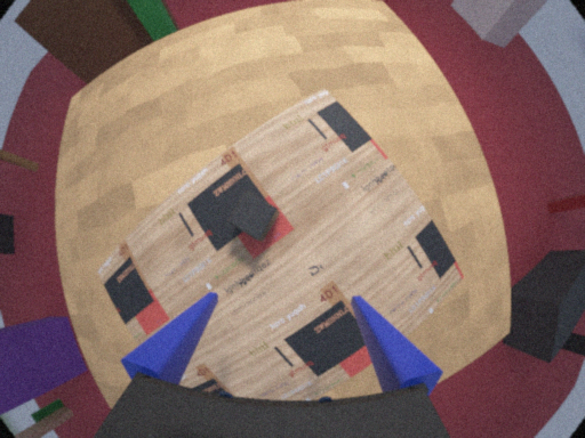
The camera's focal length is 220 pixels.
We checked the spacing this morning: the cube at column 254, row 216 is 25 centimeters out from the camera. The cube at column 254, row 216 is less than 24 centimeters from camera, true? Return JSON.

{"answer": false}

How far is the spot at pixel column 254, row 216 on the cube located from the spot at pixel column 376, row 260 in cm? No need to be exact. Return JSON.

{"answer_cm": 18}

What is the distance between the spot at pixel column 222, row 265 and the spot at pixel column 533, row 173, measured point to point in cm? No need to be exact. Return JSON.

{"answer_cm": 224}

